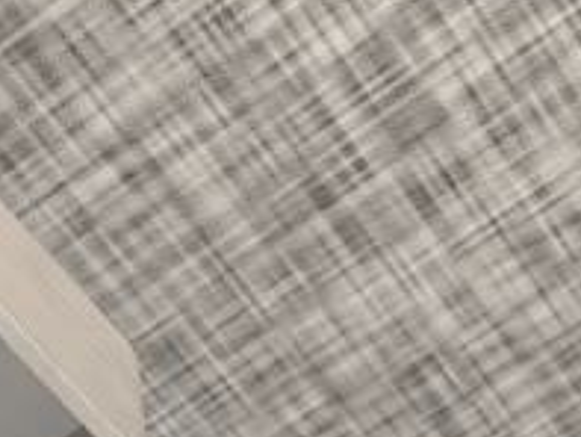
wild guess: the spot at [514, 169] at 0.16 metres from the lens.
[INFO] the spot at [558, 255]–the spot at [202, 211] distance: 0.13 metres
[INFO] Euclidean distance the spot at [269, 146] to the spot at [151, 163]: 0.04 metres
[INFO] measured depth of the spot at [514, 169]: 0.4 metres
